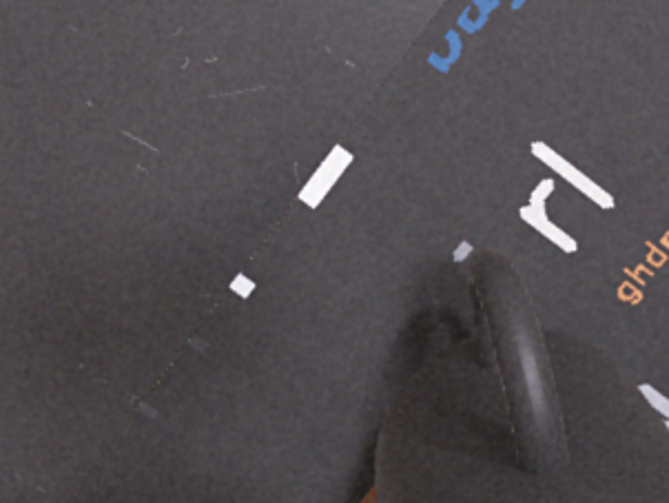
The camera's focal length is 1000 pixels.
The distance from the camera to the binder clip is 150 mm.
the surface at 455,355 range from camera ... 271 mm
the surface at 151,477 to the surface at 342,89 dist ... 124 mm
